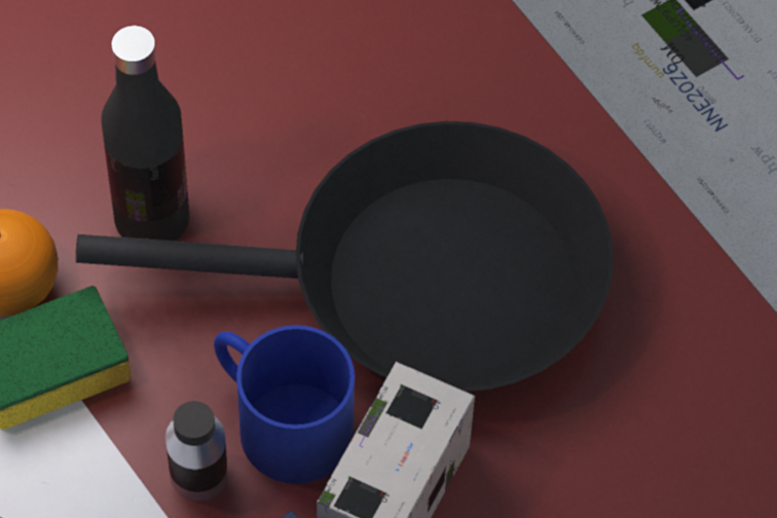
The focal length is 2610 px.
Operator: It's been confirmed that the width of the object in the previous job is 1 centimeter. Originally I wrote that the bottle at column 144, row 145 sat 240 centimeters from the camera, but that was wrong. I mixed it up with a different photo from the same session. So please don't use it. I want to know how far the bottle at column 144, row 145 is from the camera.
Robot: 192 centimeters
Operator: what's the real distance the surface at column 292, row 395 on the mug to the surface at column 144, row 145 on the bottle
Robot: 22 centimeters
